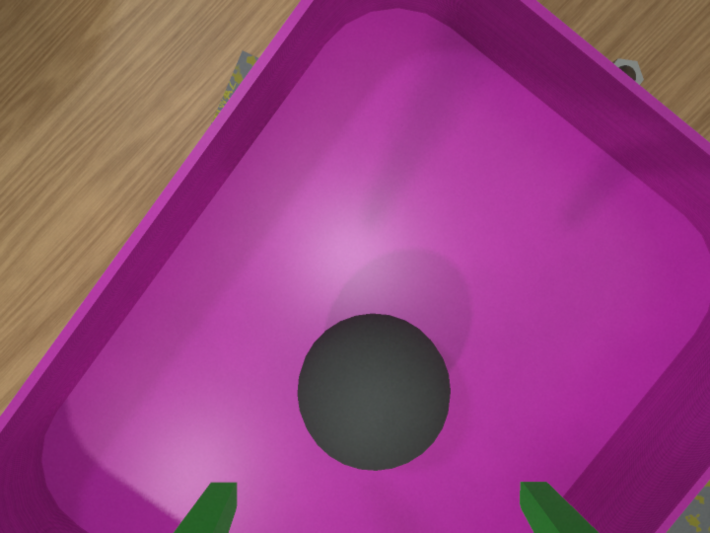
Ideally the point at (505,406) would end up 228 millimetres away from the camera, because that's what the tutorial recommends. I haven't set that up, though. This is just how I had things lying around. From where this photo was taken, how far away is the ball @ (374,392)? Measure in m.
I'd say 0.201 meters.
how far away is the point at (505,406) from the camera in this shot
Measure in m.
Roughly 0.271 meters.
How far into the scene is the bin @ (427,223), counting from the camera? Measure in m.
It's about 0.262 meters away.
